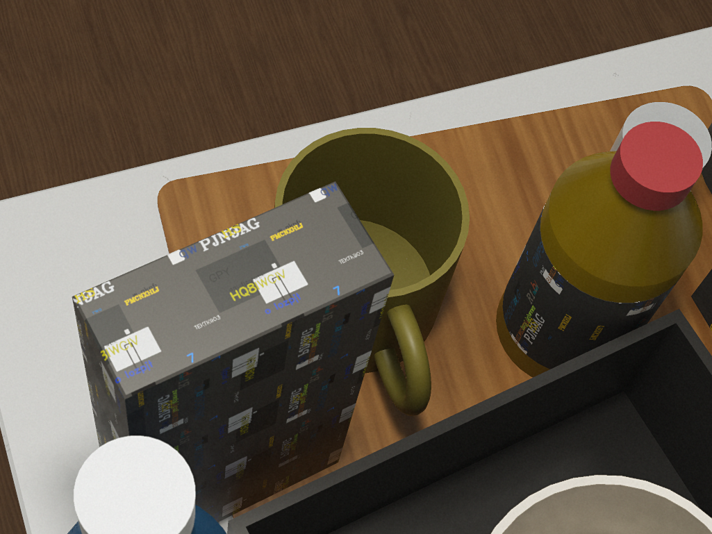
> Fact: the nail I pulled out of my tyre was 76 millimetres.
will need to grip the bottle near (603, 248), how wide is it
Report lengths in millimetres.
About 59 mm.
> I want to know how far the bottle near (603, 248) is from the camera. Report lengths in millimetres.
About 505 mm.
